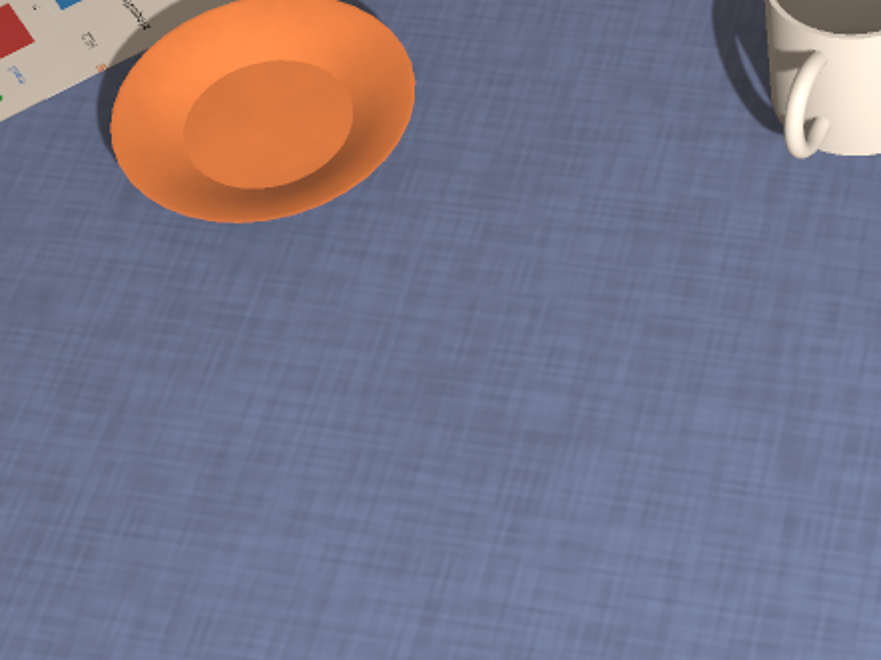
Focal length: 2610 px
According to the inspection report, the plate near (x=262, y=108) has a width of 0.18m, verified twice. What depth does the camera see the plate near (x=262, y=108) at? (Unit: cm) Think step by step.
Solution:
Real span = 18.0 cm, as given
Opposite edges: (118, 156), (409, 59)
Span in pixels = √((409 − 118)² + (156 − 59)²) = 307 px
Depth = focal length × real span / span in pixels = 2610 × 18.0 / 307 = 153.0 cm
